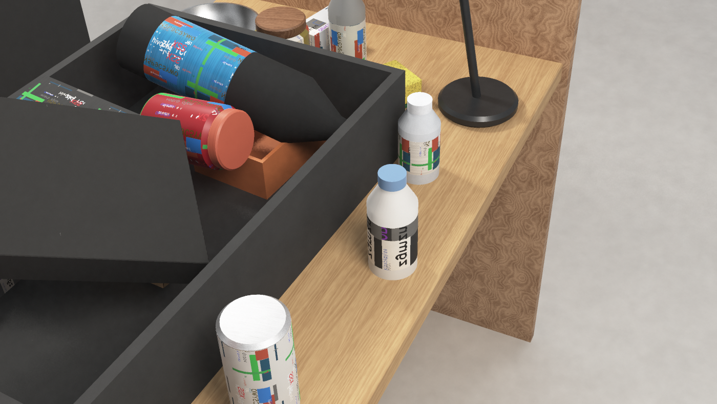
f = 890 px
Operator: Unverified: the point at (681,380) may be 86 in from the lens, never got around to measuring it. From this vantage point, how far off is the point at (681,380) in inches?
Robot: 64
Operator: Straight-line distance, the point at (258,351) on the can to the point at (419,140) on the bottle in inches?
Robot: 15.7
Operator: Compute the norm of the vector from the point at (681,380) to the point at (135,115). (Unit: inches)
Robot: 45.2
